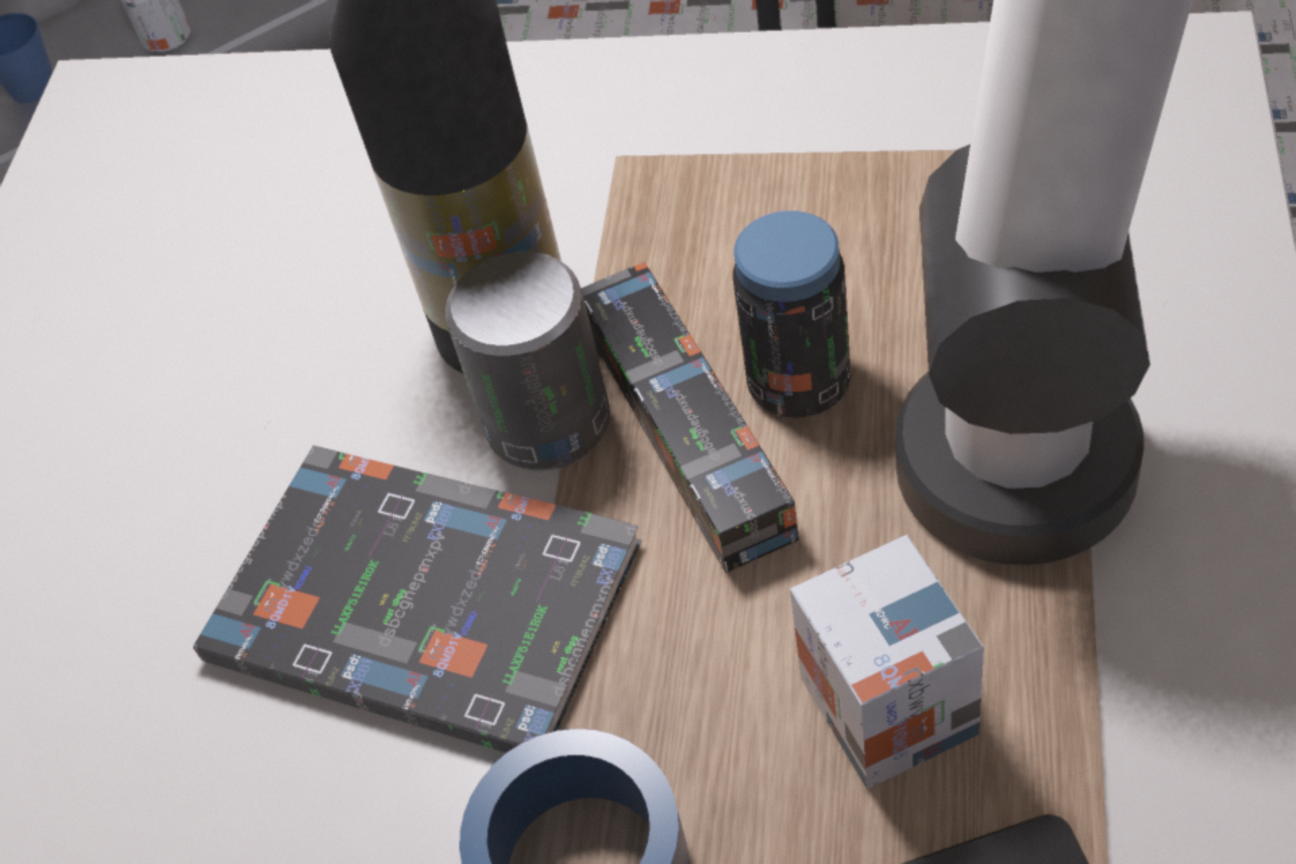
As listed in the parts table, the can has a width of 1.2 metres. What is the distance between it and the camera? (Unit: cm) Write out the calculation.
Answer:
1.2 metres can't be right, so I'll go by the picture.
Physical size: about 7.1 cm
Edges: (468, 381), (593, 340)
Apparent size = sqrt((593 - 468)^2 + (381 - 340)^2) = 132 px
Focal length: about 1670 px
Distance from the camera = focal length * physical size / apparent size = 1670 * 7.1 / 132 = 89.8 cm
